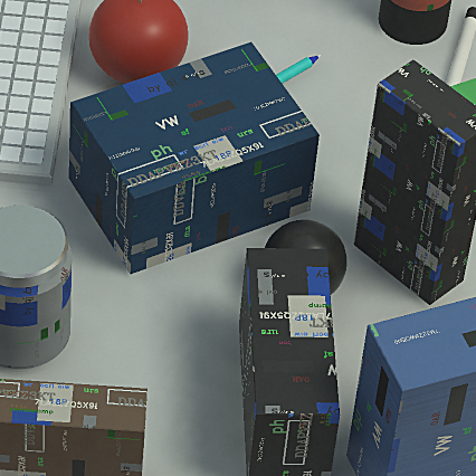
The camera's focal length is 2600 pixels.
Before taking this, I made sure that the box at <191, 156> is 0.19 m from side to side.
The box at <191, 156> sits 2.01 m from the camera.
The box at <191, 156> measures 0.19 m across.
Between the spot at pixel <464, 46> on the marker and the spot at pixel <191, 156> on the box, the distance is 0.33 m.
